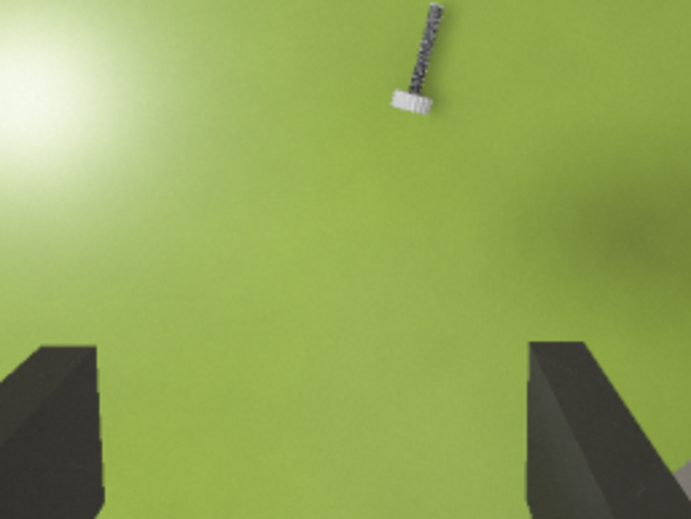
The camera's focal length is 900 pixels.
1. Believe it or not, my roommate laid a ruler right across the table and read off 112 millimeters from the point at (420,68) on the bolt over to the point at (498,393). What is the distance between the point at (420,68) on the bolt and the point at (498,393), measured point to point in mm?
112 millimeters
